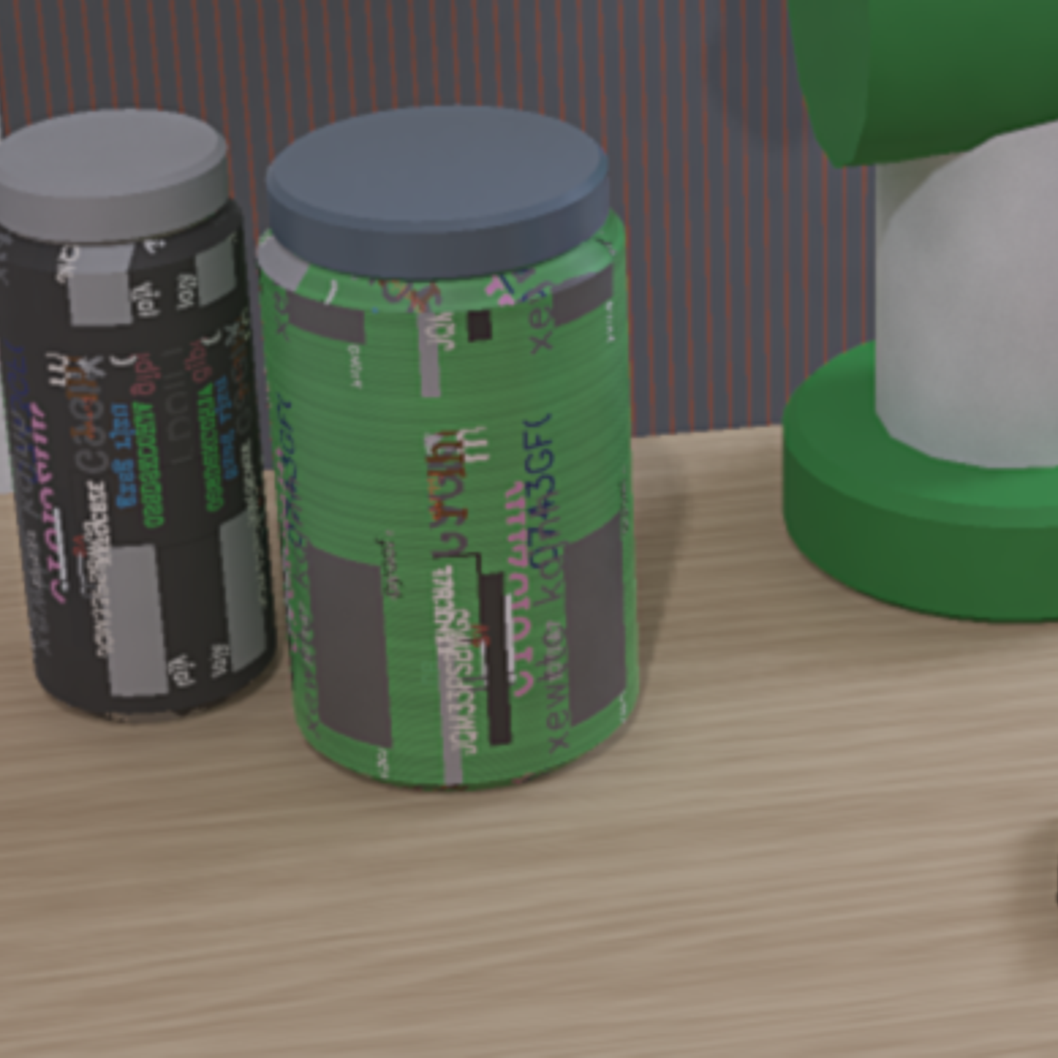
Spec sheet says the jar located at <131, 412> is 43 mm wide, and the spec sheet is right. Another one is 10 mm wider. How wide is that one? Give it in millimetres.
53 mm
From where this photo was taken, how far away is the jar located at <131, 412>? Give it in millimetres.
532 mm
